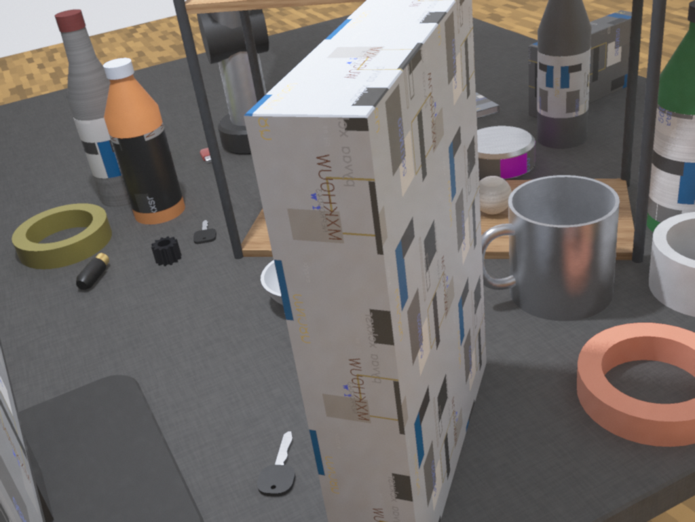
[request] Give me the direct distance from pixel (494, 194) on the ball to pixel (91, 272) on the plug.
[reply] ~42.4 cm
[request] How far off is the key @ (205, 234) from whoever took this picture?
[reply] ~88 cm
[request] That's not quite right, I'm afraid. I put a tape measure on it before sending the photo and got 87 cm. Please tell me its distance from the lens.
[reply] 87 cm
